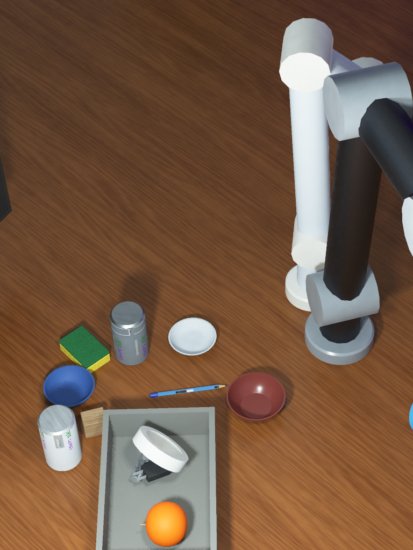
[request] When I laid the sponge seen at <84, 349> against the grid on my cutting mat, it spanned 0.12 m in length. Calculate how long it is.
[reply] 0.12 m
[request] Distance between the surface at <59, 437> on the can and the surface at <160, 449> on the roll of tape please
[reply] 0.23 m
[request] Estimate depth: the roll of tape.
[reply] 2.85 m
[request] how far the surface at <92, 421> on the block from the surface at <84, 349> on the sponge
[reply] 0.23 m
